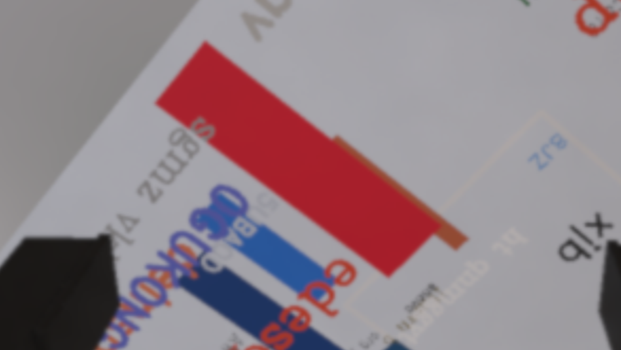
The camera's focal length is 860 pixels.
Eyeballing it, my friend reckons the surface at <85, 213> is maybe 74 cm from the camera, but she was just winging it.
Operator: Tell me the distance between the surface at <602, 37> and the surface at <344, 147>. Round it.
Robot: About 8 cm
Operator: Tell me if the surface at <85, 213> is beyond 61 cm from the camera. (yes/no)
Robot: No
